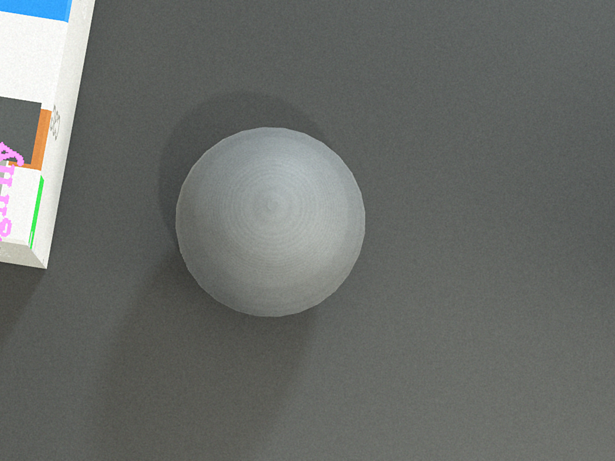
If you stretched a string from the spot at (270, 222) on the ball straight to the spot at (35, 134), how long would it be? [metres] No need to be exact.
0.05 meters.

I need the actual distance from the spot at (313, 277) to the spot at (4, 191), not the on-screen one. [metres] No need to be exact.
0.06 meters.

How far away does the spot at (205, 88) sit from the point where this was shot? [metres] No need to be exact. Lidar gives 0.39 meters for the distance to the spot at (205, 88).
0.39 meters.

